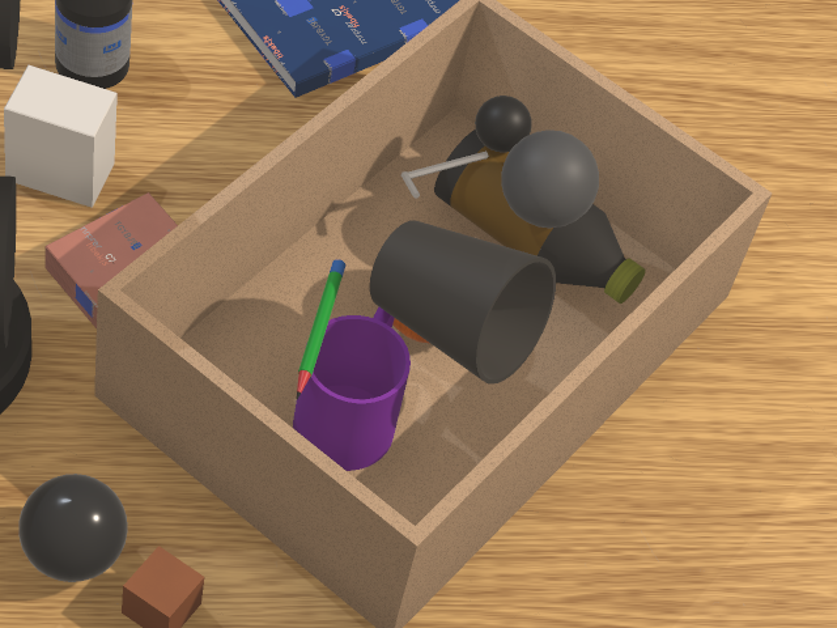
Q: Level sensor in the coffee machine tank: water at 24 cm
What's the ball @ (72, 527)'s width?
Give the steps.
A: Distance from the camera ~ 132.4 cm
Opposite edges: (34, 566), (111, 489)
Apparent size = sqrt((111 - 34)**2 + (566 - 489)**2) = 109 px
Focal length ~ 2160 px
Real size = distance from the camera * apparent size / focal length = 132.4 * 109 / 2160 = 6.7 cm
